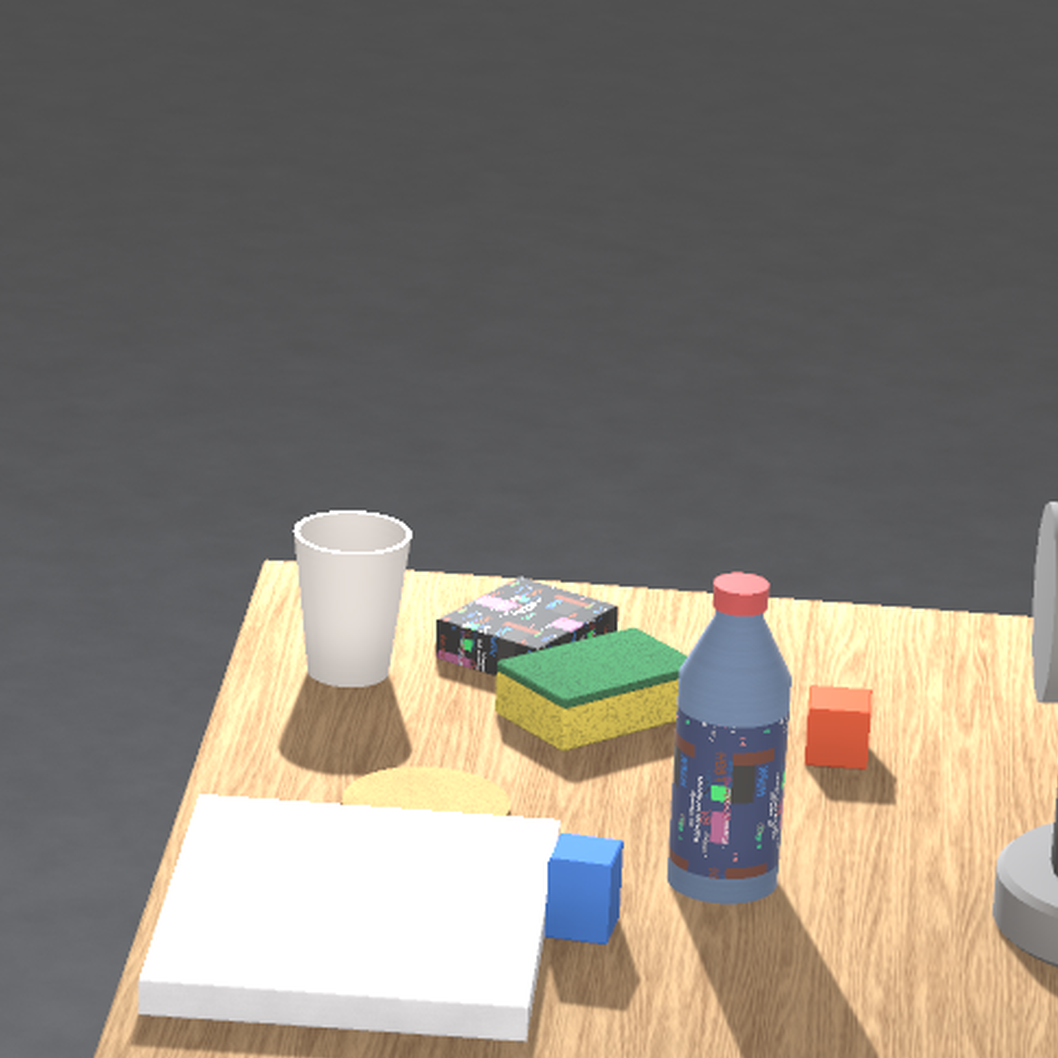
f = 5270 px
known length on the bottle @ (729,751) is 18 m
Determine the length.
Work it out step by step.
18 m can't be right, so I'll go by the picture.
Distance ≈ 286.3 cm
Endpoints: (720, 902), (742, 574)
Span in the image = √((742 − 720)² + (902 − 574)²) = 329 px
Real span = distance × span in the image ÷ focal length = 286.3 × 329 ÷ 5270 = 17.9 cm
